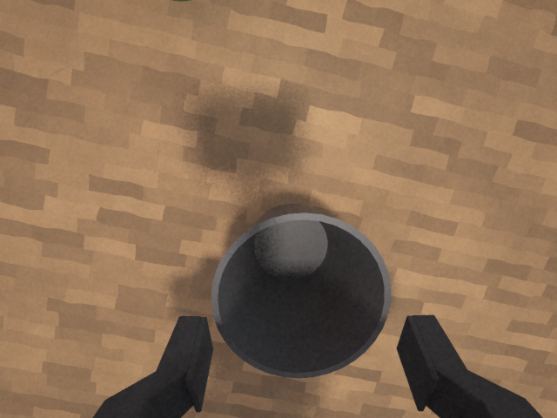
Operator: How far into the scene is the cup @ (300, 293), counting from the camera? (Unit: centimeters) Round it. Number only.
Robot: 20
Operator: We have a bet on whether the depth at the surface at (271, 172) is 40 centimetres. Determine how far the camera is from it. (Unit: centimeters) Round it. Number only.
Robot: 21
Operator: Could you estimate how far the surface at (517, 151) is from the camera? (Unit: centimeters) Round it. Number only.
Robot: 21
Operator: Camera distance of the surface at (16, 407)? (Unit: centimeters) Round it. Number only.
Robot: 24
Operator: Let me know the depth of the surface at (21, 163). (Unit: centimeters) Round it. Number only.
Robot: 20
